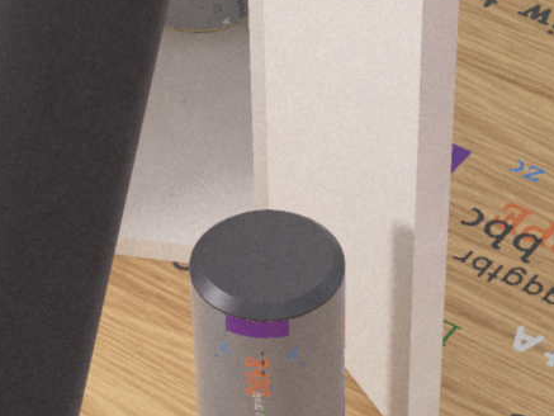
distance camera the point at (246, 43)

Around 42.7 inches.

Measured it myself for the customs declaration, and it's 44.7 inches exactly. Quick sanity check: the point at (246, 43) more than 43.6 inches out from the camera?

Yes.

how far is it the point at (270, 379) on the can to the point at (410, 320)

It comes to 3.3 inches.

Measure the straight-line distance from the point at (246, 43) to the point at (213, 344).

Straight line: 12.3 inches.

